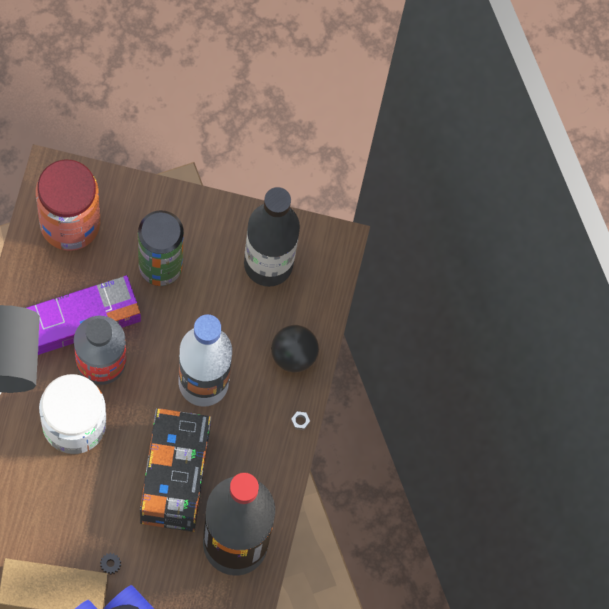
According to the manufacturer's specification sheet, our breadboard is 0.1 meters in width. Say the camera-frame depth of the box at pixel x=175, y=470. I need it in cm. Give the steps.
True span ≈ 6.5 cm
Opposite edges: (147, 465), (203, 474)
Span in pixels = √((203 − 147)² + (474 − 465)²) = 57 px
Focal length ≈ 2480 px
Distance from the camera = focal length × true span ÷ span in pixels = 2480 × 6.5 ÷ 57 = 282.8 cm
